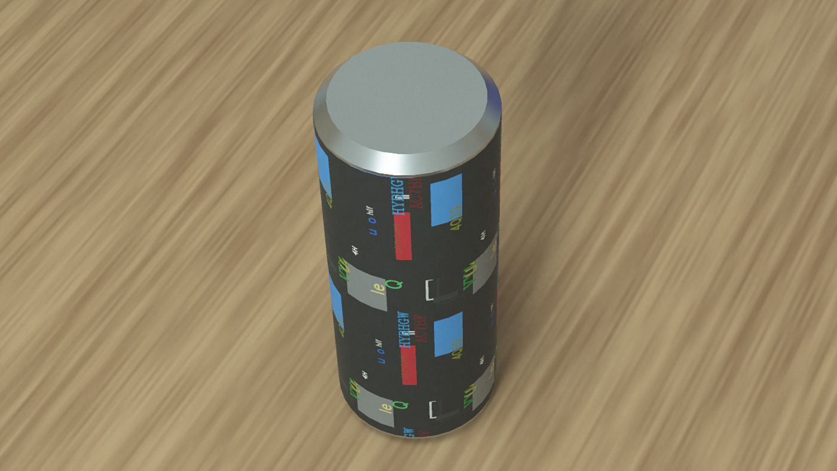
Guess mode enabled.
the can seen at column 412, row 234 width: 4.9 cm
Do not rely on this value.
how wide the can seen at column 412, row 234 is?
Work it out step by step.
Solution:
Distance from the camera ~ 48.7 cm
Opposite edges: (325, 240), (498, 240)
Span in the image = 498 - 325 = 173 px
Focal length ~ 1640 px
Physical span = distance from the camera * span in the image / focal length = 48.7 * 173 / 1640 = 5.1 cm
